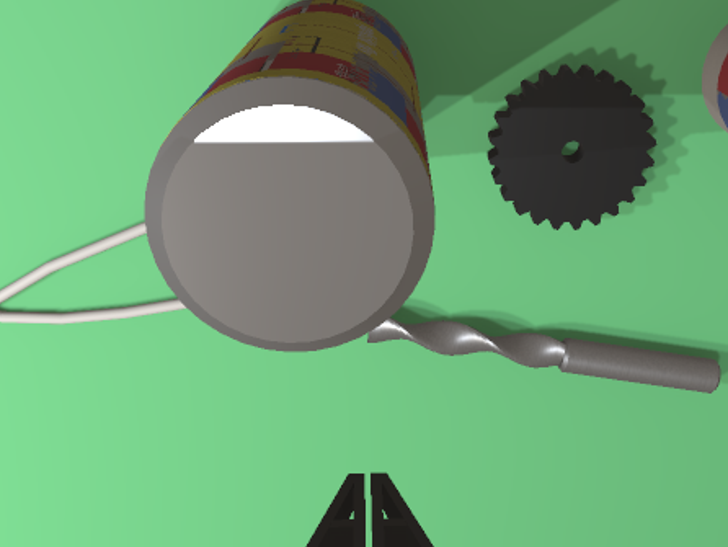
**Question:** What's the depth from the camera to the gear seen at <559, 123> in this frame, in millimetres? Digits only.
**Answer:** 287

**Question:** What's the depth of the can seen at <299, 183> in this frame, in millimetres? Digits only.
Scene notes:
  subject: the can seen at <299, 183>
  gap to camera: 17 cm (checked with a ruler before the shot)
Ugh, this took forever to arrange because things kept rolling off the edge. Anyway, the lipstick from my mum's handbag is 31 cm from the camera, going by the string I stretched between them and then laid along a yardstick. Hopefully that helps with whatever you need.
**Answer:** 170

